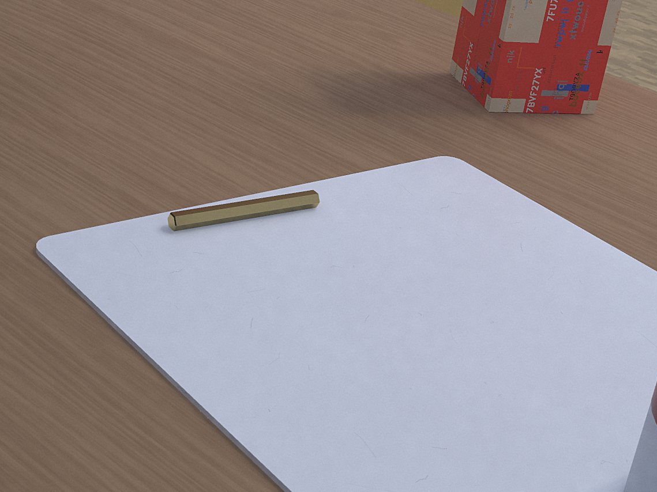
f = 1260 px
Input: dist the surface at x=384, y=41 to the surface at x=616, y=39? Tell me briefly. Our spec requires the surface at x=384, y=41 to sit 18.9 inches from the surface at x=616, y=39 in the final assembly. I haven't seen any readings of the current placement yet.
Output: ~136.5 inches
